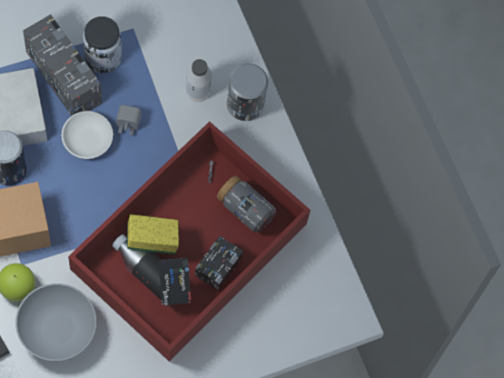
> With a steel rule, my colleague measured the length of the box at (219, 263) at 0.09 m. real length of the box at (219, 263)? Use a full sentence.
The span of the box at (219, 263) along its longest direction is 0.09 m.
